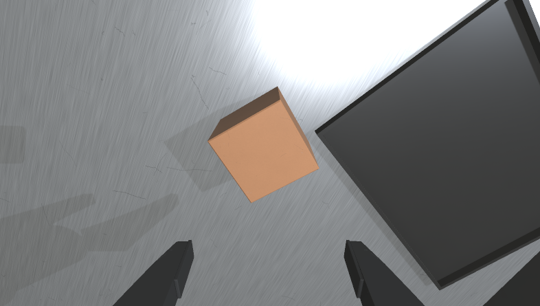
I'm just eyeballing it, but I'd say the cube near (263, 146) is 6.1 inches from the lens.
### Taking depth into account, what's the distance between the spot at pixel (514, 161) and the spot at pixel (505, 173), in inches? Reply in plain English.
Looks like 0.5 inches.

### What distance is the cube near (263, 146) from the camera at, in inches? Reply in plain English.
7.1 inches.

